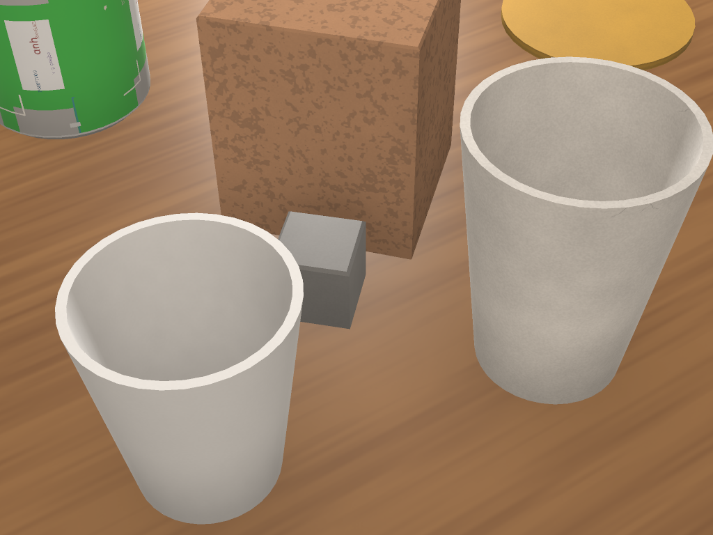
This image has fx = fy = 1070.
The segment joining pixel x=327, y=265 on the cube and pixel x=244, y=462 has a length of 8.6 cm.
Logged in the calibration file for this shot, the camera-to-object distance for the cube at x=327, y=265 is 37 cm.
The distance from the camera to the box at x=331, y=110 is 37.4 cm.
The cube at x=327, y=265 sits 37 cm from the camera.
